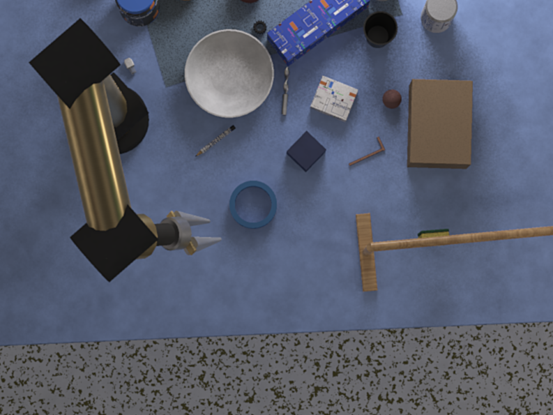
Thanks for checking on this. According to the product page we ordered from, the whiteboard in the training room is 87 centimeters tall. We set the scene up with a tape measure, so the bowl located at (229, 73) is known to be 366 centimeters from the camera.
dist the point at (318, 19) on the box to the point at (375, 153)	30 centimeters
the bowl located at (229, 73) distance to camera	366 centimeters
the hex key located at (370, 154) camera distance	365 centimeters
